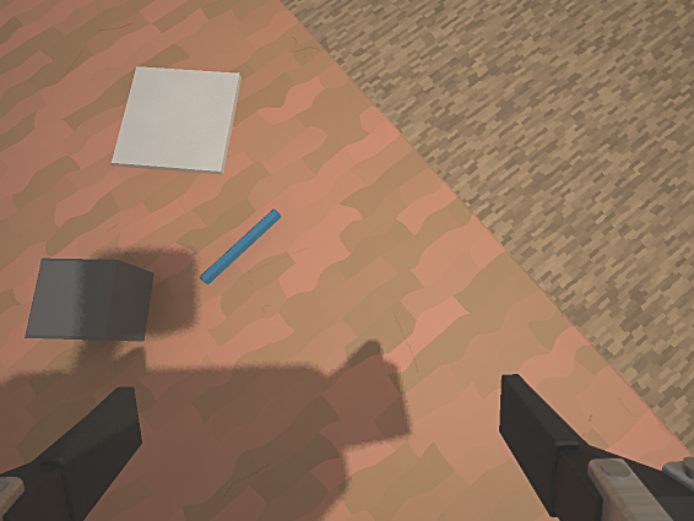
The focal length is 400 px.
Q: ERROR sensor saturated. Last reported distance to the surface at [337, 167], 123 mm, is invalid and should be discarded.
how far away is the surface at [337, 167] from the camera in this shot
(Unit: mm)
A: 222 mm
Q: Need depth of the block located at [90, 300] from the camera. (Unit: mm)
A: 174 mm
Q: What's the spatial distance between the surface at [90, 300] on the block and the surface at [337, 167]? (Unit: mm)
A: 137 mm
